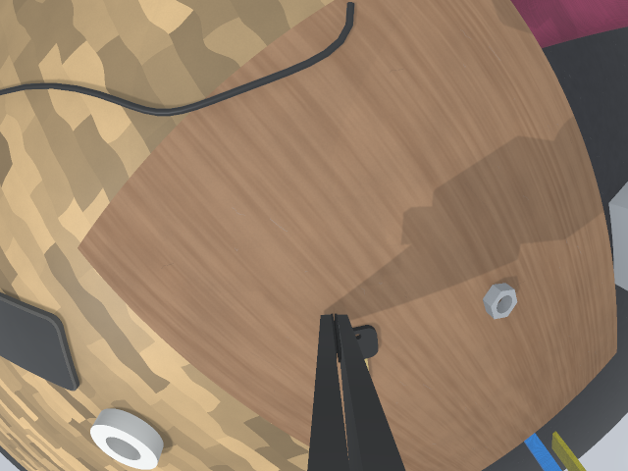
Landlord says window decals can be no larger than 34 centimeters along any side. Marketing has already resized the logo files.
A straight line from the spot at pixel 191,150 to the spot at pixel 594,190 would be 26 centimeters long.
